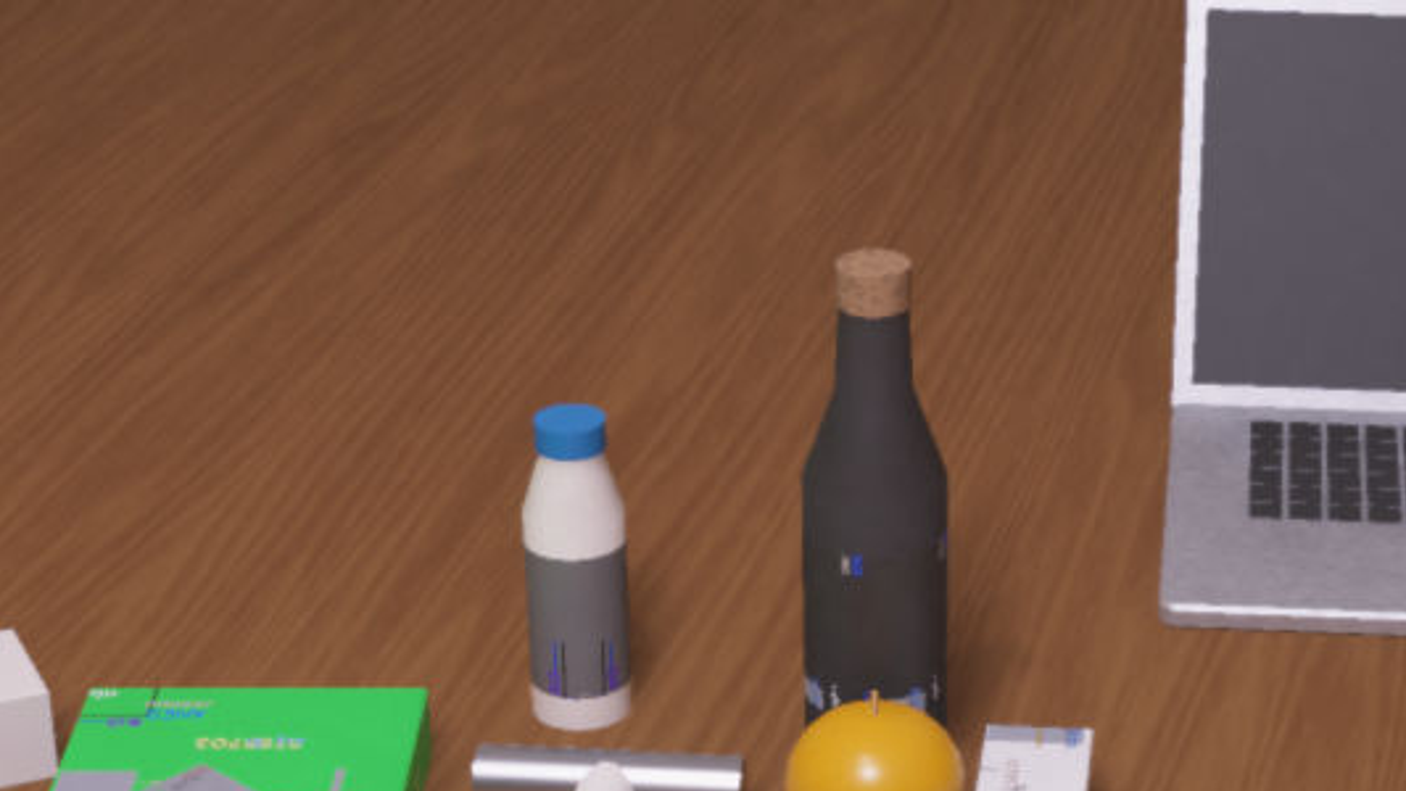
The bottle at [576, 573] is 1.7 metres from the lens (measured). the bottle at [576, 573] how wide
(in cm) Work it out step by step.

Distance = 170.0 cm (your figure)
Edges: (525, 569), (625, 564)
Size in pixels = sqrt((625 - 525)^2 + (569 - 564)^2) = 100 px
Focal length: about 3860 px
Physical size = distance * size in pixels / focal length = 170.0 * 100 / 3860 = 4.4 cm
